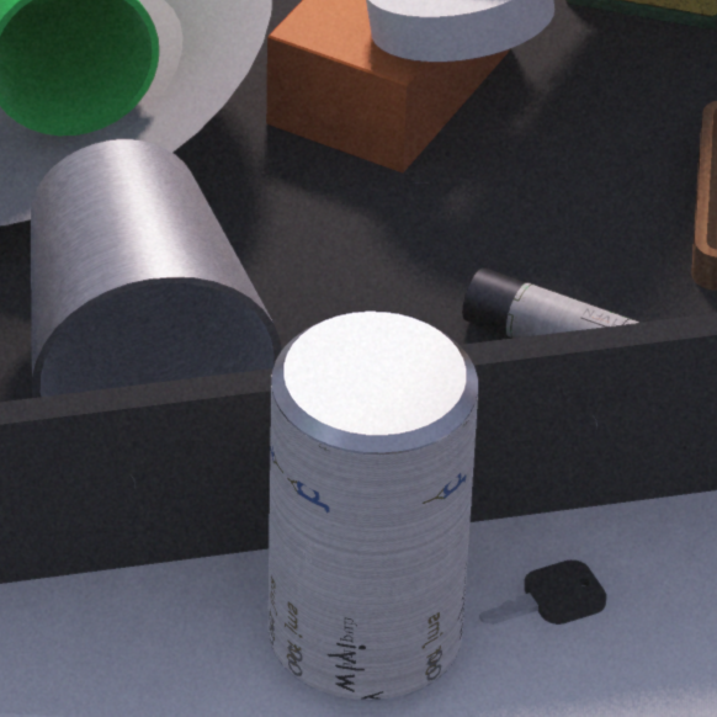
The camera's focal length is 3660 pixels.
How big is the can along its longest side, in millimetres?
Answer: 132 mm
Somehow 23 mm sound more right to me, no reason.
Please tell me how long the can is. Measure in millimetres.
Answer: 132 mm
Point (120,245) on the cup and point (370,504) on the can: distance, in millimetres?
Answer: 159 mm
